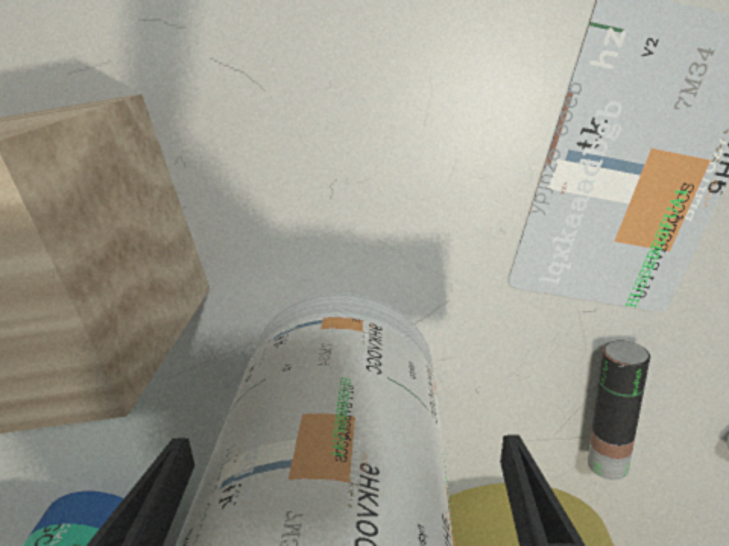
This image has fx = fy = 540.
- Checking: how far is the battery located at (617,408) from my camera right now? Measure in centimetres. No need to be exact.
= 17
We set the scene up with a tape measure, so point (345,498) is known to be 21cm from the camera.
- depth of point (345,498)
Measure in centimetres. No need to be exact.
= 21
